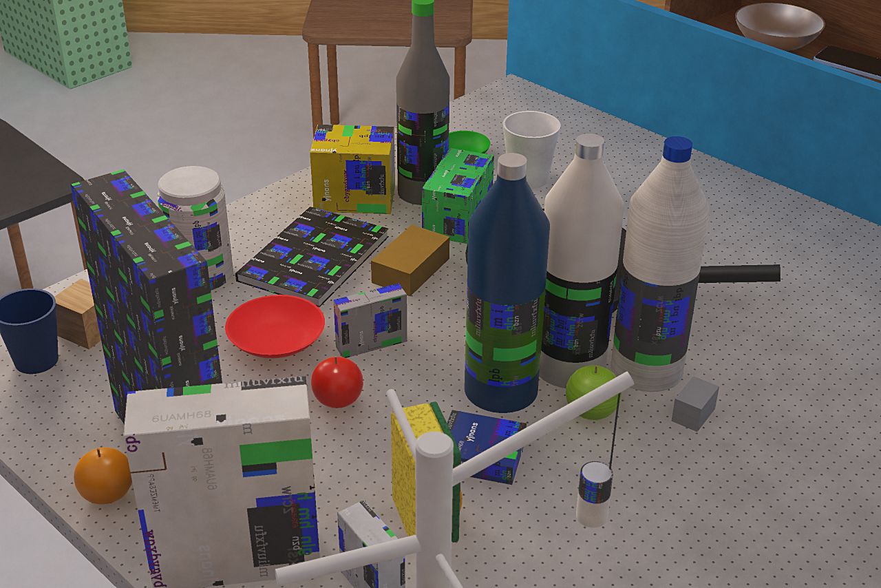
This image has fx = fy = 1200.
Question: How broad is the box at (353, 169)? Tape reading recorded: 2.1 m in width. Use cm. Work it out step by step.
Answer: 2.1 m can't be right, so I'll go by the picture.
Depth ≈ 170.9 cm
Endpoints: (311, 168), (394, 170)
Apparent size = √((394 - 311)² + (170 - 168)²) = 83 px
Physical size = depth · apparent size / focal length = 170.9 · 83 / 1200 = 11.8 cm
